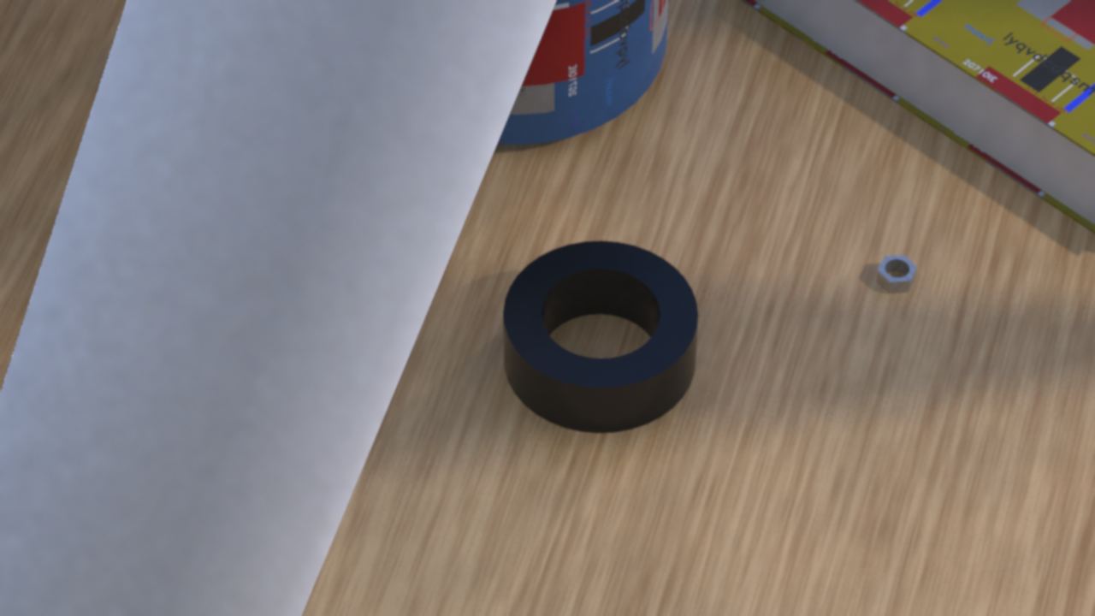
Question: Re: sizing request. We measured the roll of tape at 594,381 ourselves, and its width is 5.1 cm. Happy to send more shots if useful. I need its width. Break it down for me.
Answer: Physical span ~ 5.1 cm (given)
No estimate is needed, so the answer is 5.1 cm.
